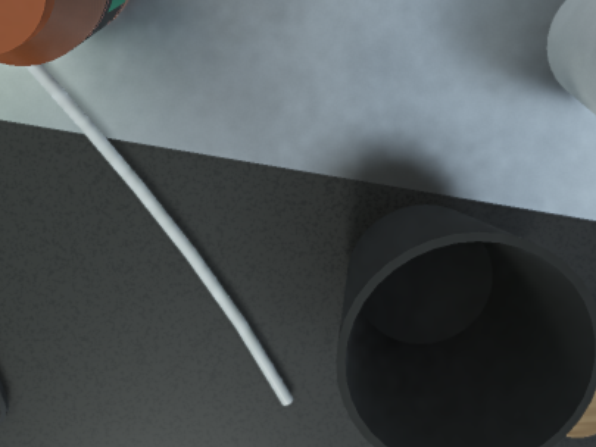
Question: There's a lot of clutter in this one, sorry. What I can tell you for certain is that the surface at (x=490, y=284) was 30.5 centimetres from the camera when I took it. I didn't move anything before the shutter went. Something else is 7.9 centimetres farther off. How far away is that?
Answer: 38.4 centimetres

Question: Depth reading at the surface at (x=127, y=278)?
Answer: 29.9 centimetres

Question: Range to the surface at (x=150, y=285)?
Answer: 30.1 centimetres

